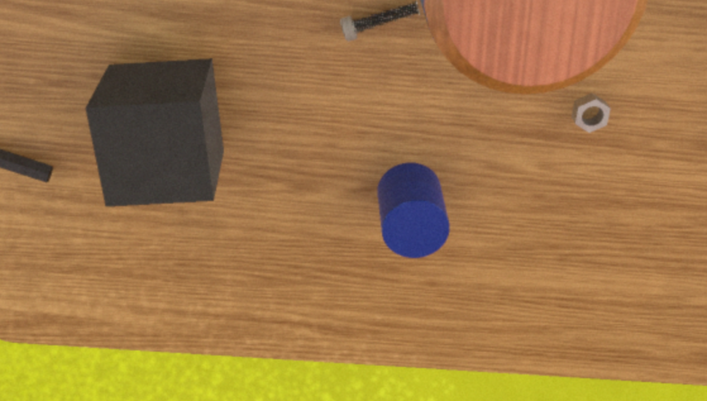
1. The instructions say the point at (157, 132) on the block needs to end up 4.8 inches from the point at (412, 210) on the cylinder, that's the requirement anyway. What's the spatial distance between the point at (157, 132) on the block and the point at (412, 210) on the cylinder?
4.1 inches
